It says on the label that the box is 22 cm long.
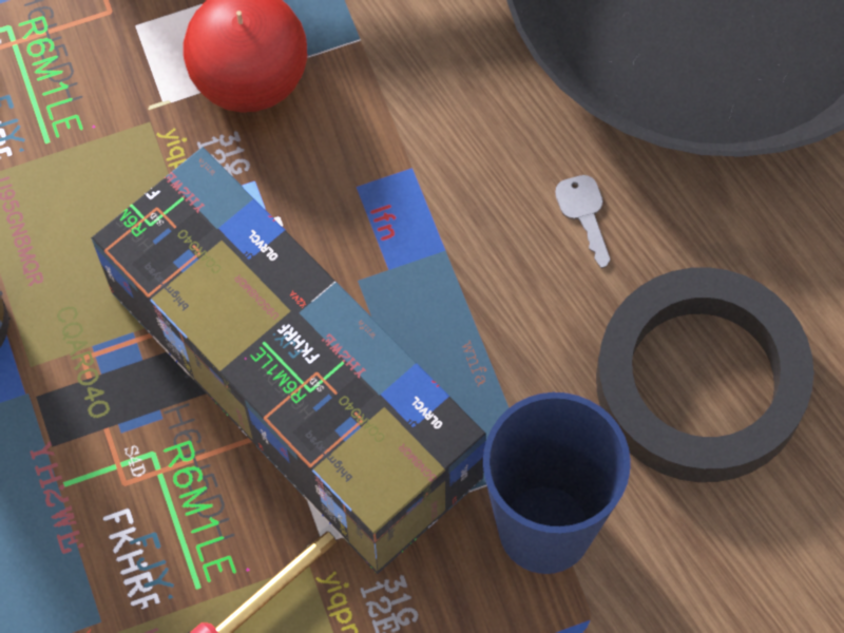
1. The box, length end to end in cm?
22 cm
